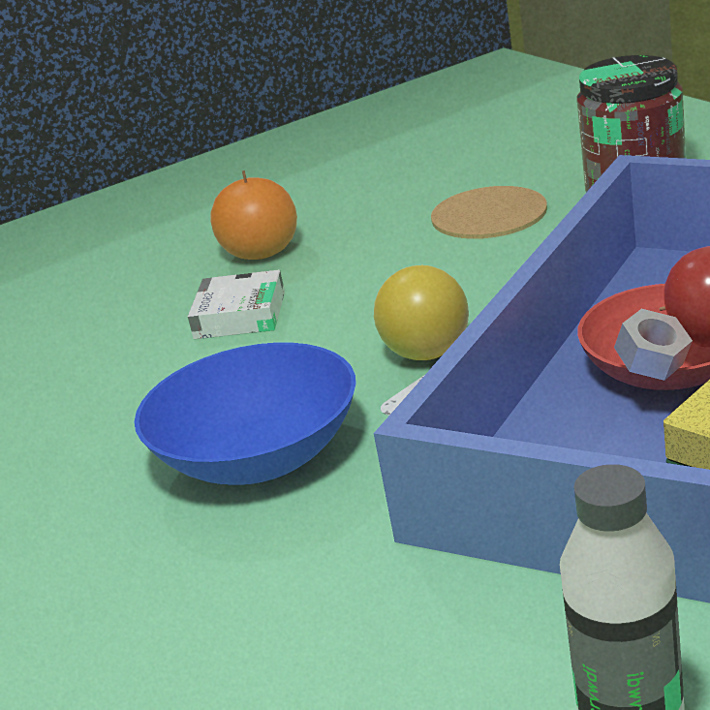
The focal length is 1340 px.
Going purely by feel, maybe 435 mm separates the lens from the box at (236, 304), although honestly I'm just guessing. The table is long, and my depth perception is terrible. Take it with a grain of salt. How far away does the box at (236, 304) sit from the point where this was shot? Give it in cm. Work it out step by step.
Actual span ≈ 7.0 cm
Endpoints: (190, 310), (282, 299)
Span in the image = sqrt((282 - 190)^2 + (310 - 299)^2) = 93 px
Distance from the camera = focal length * actual span / span in the image = 1340 * 7.0 / 93 = 100.9 cm
